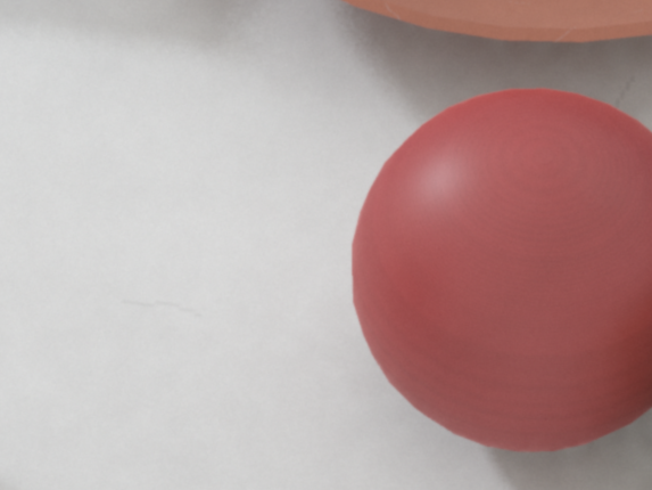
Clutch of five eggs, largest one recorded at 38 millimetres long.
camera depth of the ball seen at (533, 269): 364 millimetres
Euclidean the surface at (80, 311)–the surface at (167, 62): 57 millimetres
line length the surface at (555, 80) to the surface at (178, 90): 68 millimetres
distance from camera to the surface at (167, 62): 456 millimetres
